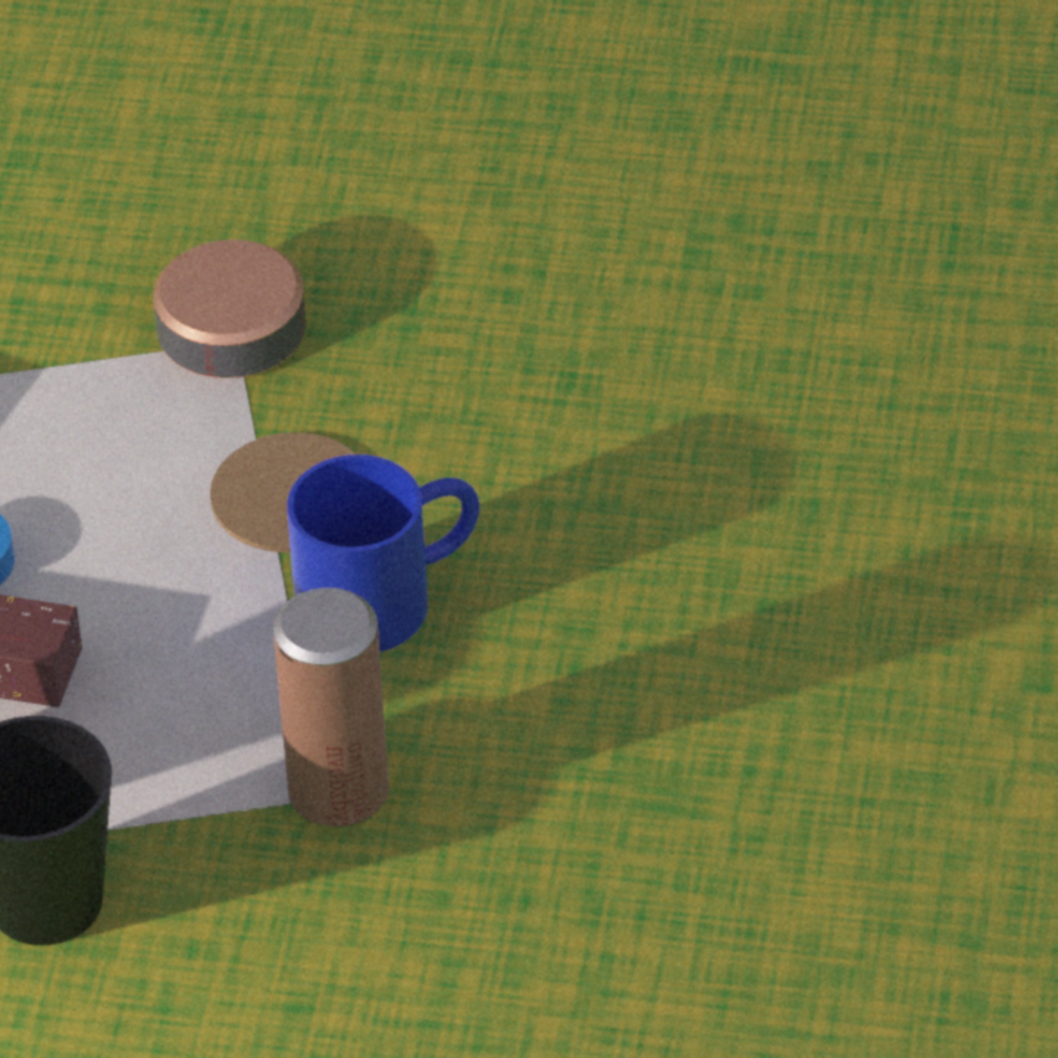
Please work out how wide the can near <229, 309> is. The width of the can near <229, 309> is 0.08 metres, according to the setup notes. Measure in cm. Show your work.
True size ≈ 8.0 cm (from the question)
So the width is 8.0 cm.
